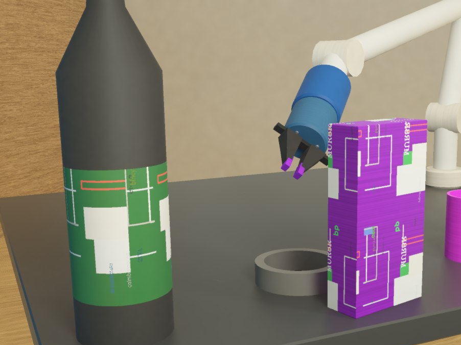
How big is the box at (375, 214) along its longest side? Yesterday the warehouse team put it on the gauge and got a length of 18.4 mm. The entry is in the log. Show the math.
18.4 mm can't be right, so I'll go by the picture.
Distance ≈ 60.6 cm
Edges: (376, 311), (377, 119)
Apparent size = √((377 - 376)² + (311 - 119)²) = 192 px
Focal length ≈ 640 px
Actual size = distance × apparent size / focal length = 60.6 × 192 / 640 = 18.2 cm
